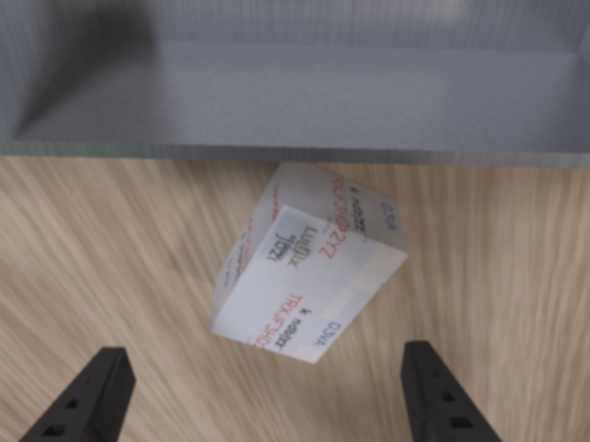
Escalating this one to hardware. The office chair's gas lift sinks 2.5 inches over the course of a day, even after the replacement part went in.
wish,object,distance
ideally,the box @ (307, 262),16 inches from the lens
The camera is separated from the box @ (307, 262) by 6 inches.
